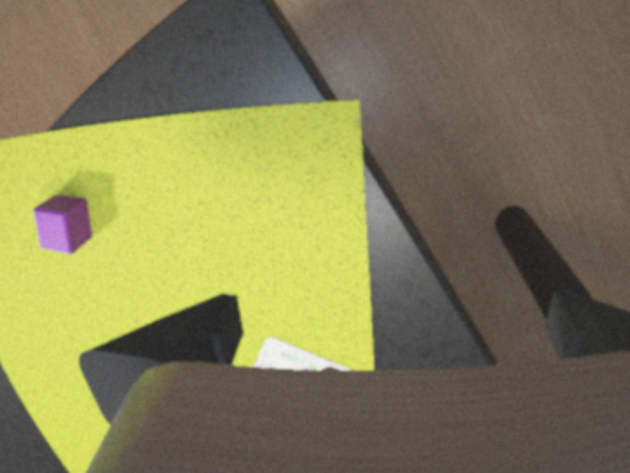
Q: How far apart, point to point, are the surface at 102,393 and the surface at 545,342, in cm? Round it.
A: About 128 cm
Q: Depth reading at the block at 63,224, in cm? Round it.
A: About 21 cm
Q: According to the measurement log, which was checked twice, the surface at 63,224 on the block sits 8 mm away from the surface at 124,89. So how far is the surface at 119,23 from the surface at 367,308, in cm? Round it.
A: About 99 cm
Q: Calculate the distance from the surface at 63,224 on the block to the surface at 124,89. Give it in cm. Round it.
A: 8 mm can't be right. It looks like about 8 cm.
